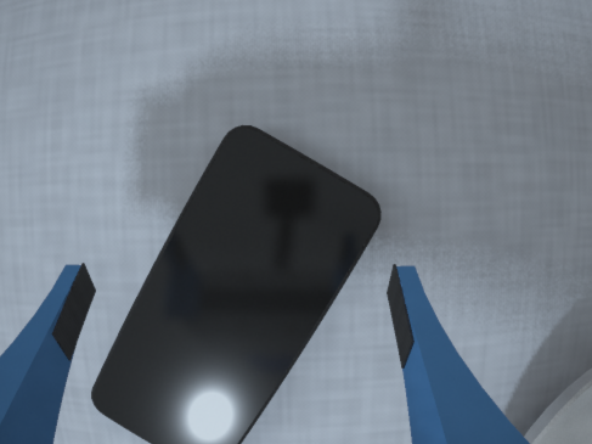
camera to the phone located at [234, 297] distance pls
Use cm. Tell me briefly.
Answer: Roughly 18.4 centimetres from the viewpoint.
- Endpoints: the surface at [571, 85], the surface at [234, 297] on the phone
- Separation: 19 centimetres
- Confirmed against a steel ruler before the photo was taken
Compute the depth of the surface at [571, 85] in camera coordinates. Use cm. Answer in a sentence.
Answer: The depth is 17.9 centimetres.
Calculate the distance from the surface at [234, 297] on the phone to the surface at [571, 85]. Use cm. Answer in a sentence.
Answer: I get 19 centimetres.
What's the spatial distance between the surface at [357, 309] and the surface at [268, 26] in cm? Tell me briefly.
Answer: 12.9 centimetres
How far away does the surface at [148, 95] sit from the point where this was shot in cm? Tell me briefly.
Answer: 17.7 centimetres.
